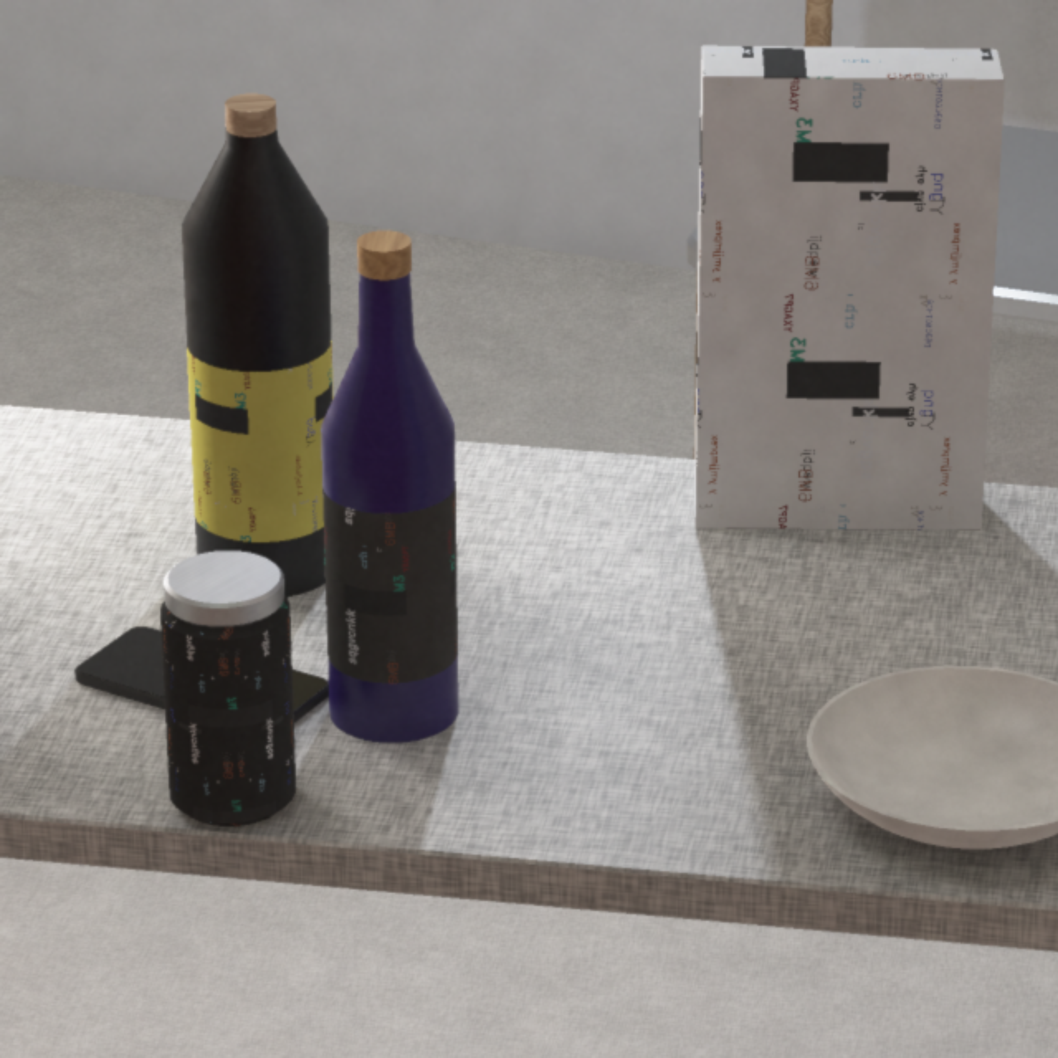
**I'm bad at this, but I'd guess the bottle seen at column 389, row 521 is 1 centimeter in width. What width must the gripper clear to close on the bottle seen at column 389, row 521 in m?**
0.07 m.

